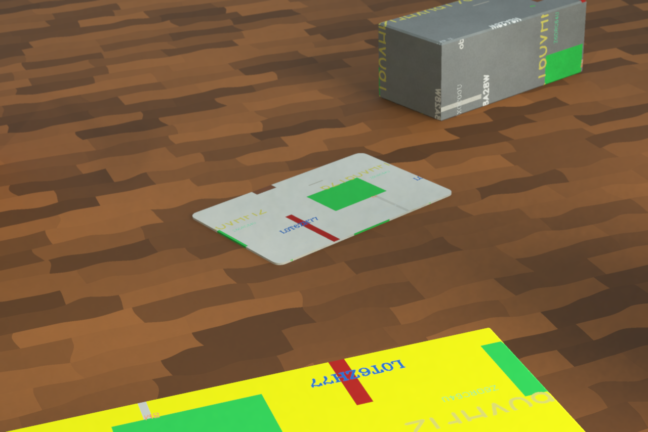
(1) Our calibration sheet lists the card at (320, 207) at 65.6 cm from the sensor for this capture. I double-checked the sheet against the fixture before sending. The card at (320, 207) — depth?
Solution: 65.6 cm.
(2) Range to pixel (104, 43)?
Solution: 91 cm.
